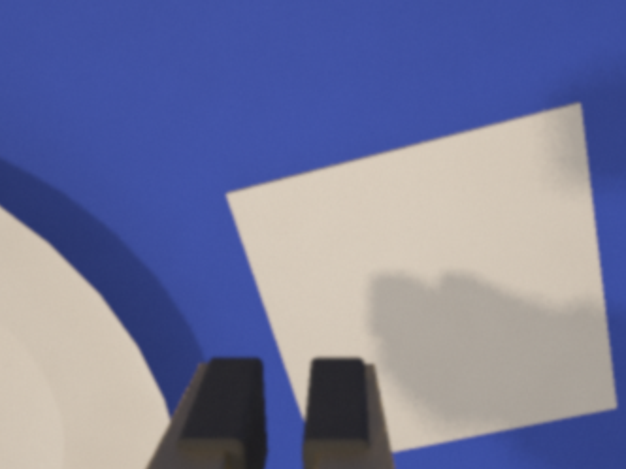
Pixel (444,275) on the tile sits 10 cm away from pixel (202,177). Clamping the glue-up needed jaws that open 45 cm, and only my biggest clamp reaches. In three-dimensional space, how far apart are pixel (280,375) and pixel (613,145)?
16 cm.
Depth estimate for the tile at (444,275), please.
24 cm.
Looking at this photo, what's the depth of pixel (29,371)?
26 cm.
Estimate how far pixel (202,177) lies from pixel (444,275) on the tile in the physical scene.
10 cm.
